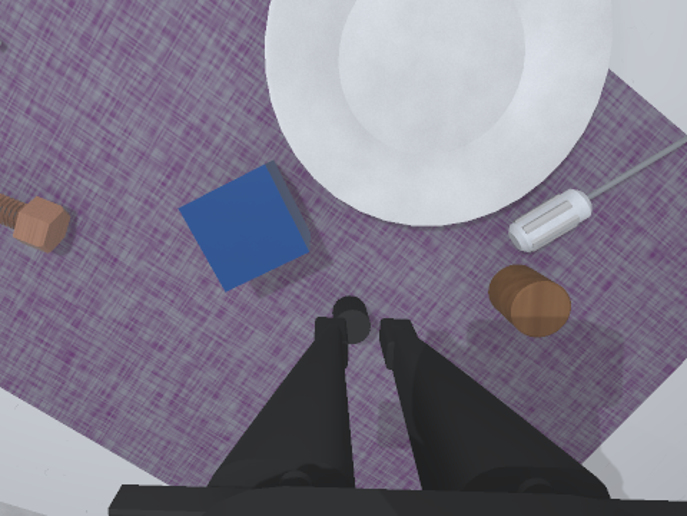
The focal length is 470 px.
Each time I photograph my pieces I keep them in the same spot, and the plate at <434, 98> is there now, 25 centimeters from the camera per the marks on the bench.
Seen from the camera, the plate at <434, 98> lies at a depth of 25 centimeters.
